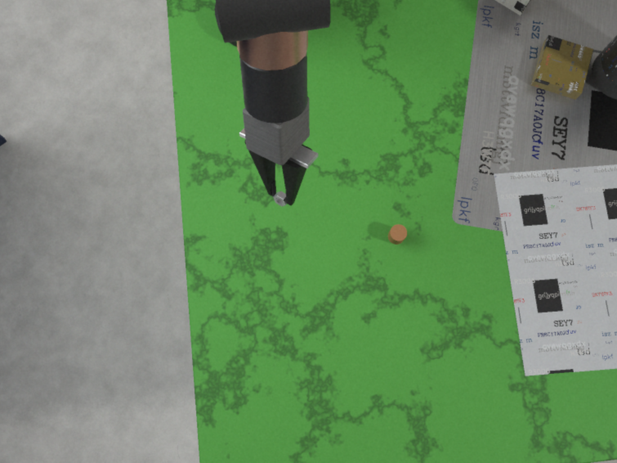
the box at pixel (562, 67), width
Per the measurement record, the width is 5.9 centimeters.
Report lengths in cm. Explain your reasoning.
Real size ≈ 5.9 cm (as stated)
Answer: 5.9 cm
